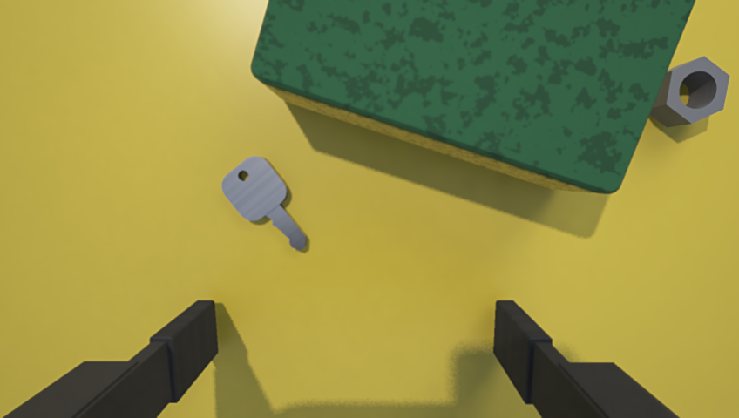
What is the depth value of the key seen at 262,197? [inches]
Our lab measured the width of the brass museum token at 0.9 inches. 5 inches.
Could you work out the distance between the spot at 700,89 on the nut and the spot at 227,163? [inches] 6.8 inches.
